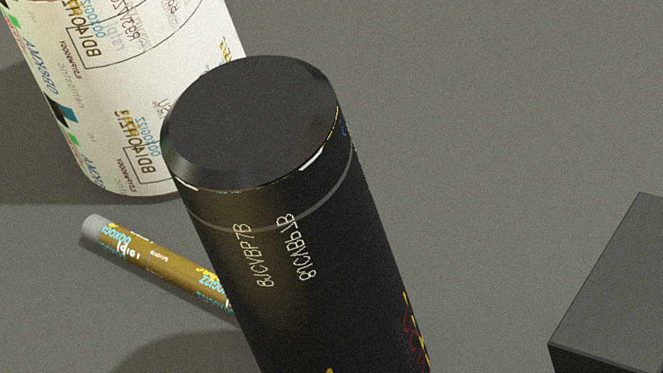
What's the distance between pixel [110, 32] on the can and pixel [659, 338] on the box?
224 mm

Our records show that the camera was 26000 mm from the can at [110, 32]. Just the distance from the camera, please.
Roughly 712 mm. The 26000 mm figure must have the wrong number or unit.

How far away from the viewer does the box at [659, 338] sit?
602 mm

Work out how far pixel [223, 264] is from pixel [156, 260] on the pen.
127 mm

